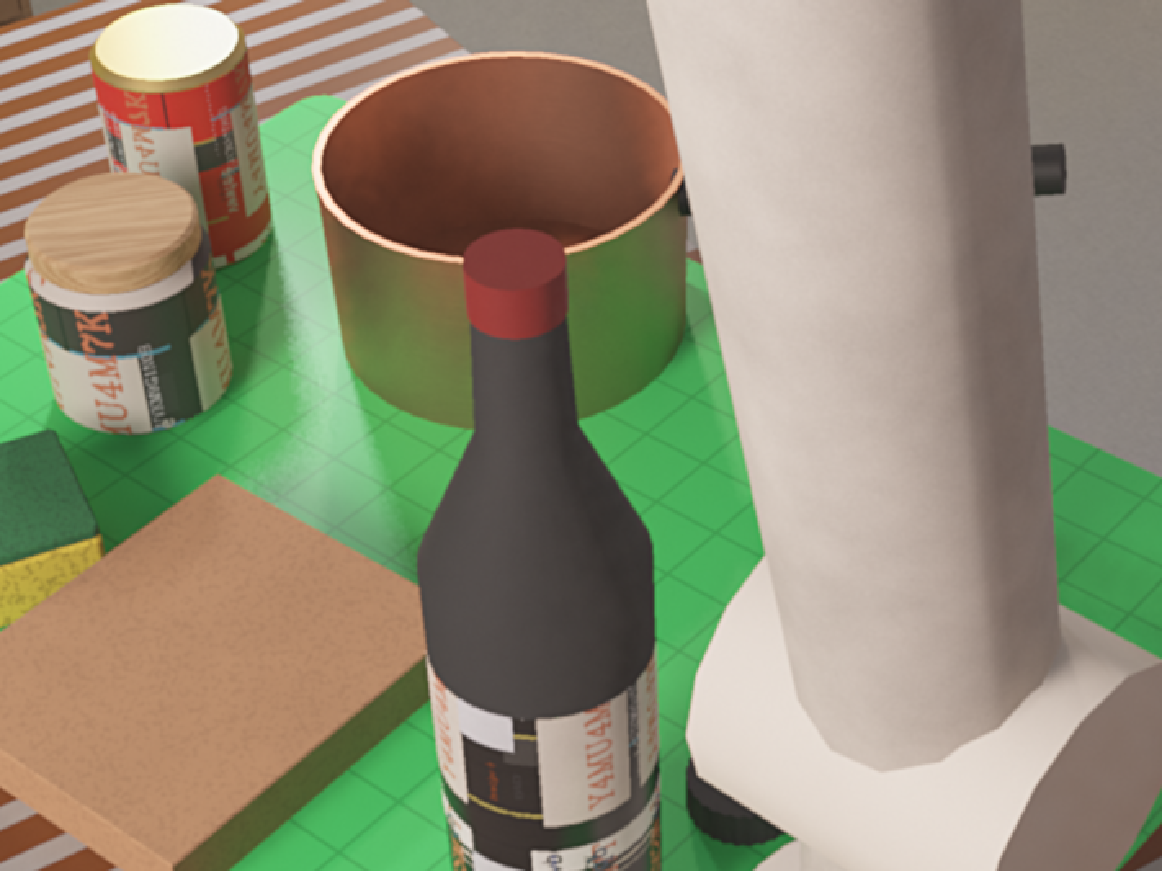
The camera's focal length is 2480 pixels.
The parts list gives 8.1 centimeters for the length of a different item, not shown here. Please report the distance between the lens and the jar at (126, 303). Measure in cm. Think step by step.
Real size ~ 11.6 cm
Edges: (101, 176), (152, 432)
Size in pixels = sqrt((152 - 101)**2 + (432 - 176)**2) = 261 px
Depth = focal length * real size / size in pixels = 2480 * 11.6 / 261 = 110.2 cm
